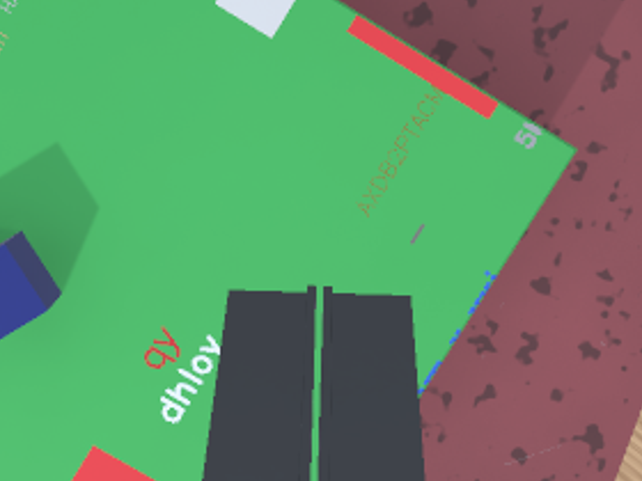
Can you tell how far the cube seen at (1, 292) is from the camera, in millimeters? It's 324 mm away.
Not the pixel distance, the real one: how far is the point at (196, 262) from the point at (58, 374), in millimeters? ~52 mm
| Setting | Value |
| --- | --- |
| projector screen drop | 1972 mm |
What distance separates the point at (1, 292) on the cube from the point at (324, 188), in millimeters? Close to 94 mm.
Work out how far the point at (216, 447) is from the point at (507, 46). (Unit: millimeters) Estimated: 299 mm.
